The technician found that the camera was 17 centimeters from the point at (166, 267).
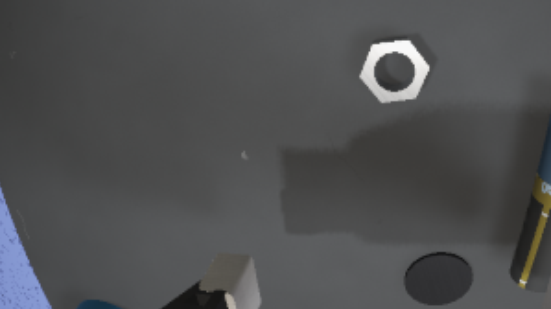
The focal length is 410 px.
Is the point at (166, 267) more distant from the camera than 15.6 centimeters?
yes

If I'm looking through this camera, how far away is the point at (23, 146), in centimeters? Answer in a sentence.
It's 16.4 centimeters away.

